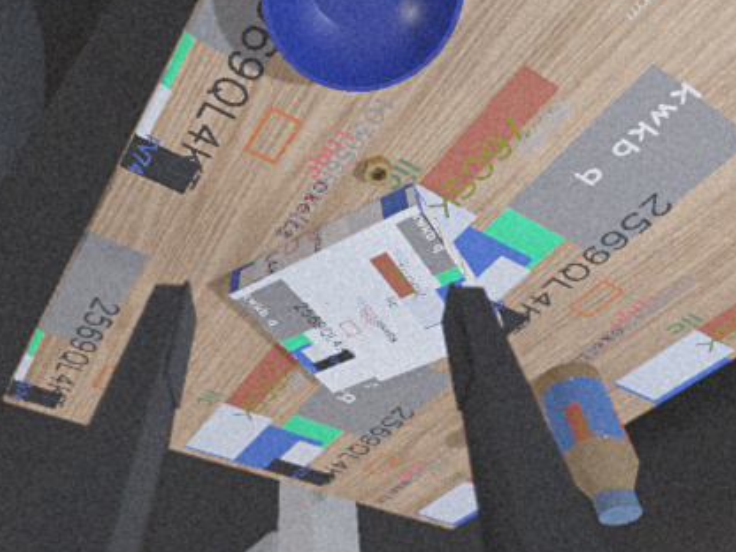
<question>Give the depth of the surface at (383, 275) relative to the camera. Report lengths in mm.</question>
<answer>Approximately 424 millimeters</answer>
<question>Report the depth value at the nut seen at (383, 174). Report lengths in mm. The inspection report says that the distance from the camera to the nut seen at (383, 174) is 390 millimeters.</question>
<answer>390 millimeters</answer>
